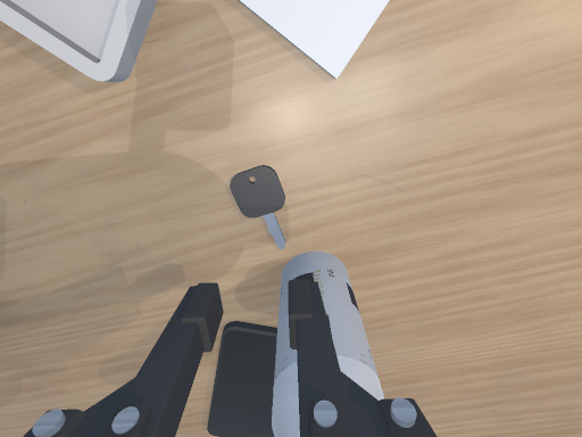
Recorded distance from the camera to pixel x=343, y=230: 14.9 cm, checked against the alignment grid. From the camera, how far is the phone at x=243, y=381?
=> It's 19.7 cm away.
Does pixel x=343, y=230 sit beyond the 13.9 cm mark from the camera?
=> Yes
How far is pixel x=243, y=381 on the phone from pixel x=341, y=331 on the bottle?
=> I get 13.3 cm.
